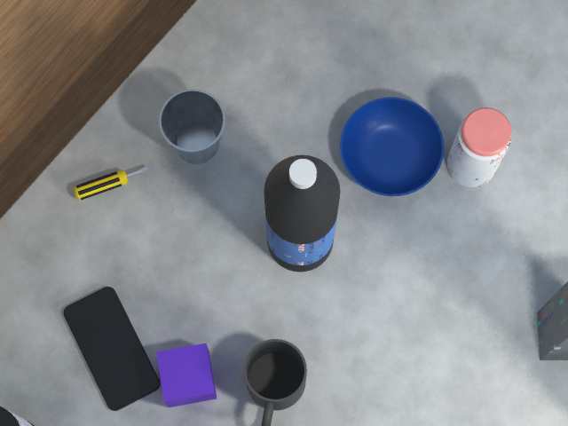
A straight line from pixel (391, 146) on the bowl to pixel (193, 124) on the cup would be 0.3 m long.
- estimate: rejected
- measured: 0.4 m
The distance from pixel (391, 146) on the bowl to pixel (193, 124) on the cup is 0.4 m.
